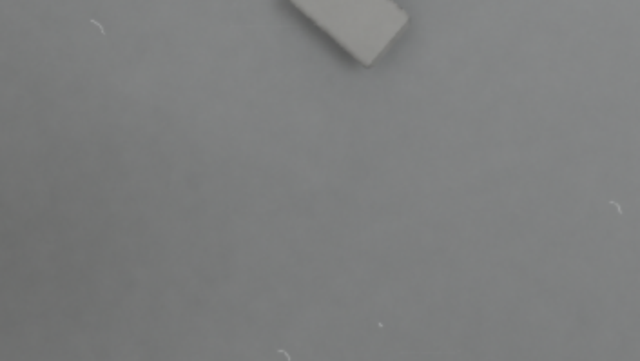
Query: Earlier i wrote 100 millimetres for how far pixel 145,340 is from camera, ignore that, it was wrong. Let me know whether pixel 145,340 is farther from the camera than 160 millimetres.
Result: Yes
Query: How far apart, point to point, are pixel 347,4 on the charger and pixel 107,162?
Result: 120 millimetres
